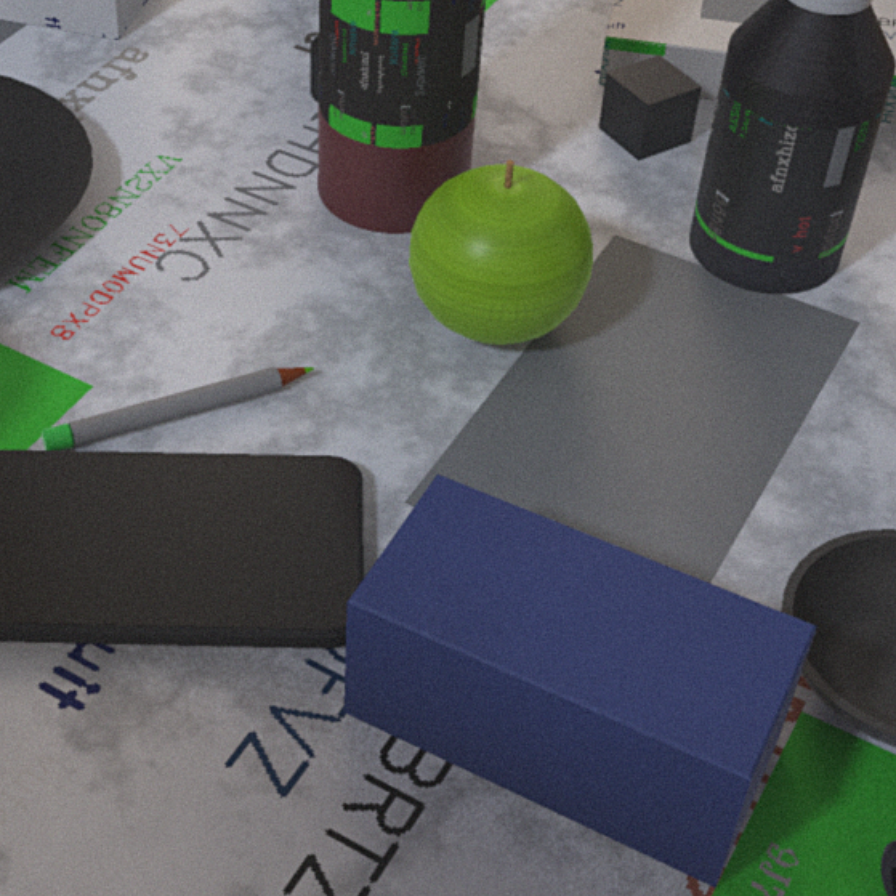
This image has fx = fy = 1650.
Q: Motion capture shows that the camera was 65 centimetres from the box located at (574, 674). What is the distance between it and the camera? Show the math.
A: Depth = 65.0 cm (given)
No estimate is needed, so the answer is 65.0 cm.
